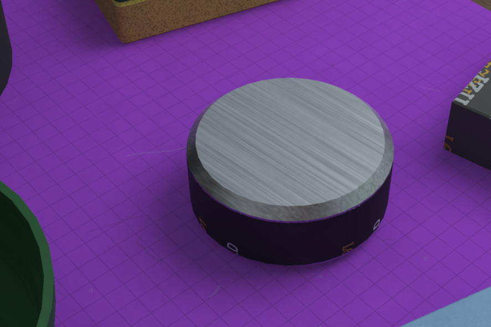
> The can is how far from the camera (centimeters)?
34.2 cm
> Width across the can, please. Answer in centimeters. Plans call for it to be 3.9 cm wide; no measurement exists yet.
8.1 cm
